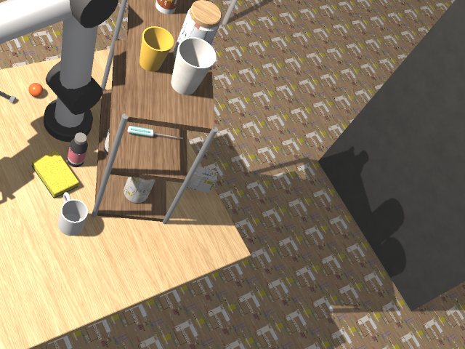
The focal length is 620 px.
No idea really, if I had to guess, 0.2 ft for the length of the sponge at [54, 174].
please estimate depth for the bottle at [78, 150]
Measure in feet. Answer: 5.3
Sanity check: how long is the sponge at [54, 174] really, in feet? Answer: 0.4
